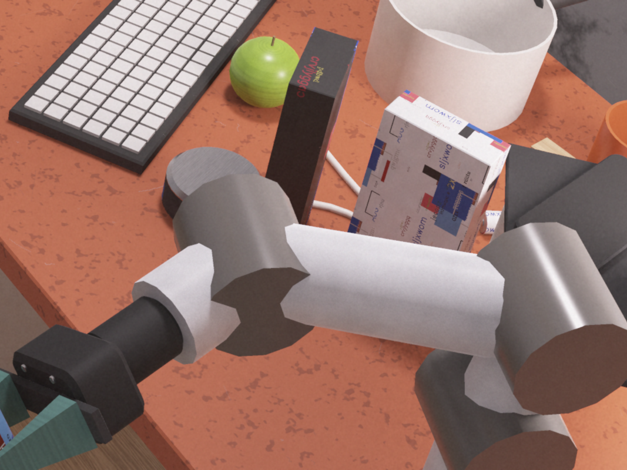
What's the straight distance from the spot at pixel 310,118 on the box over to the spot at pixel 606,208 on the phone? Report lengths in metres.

0.24 m

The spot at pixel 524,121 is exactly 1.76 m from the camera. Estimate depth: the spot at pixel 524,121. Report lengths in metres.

1.76 m

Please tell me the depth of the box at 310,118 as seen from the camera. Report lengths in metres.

1.38 m

